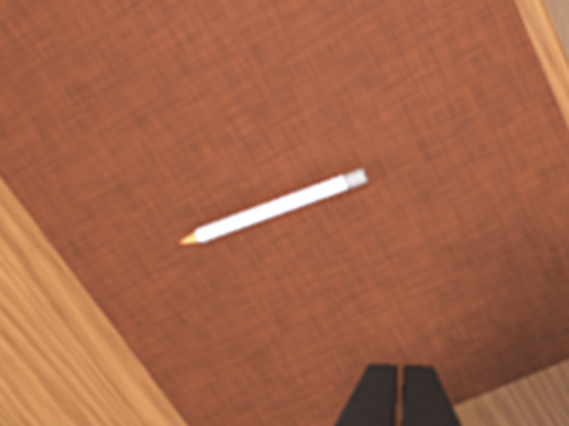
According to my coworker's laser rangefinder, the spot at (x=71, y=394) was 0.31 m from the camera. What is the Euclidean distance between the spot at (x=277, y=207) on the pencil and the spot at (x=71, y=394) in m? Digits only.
0.145
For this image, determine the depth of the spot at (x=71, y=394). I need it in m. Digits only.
0.31
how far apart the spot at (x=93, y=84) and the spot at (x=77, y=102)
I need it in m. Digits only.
0.01
